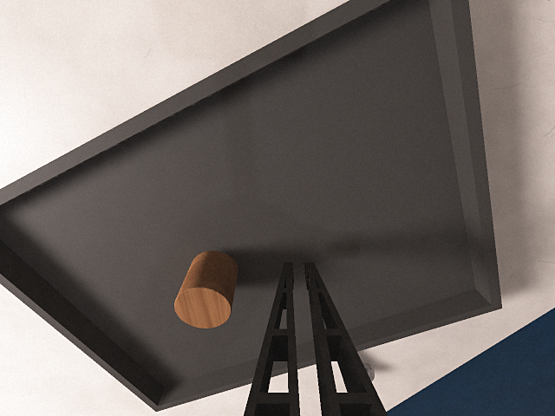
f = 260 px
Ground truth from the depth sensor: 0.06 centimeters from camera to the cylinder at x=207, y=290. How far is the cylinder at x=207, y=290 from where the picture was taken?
I think there's been a mix-up: it looks like 14.9 centimeters, not 0.06 centimeters.

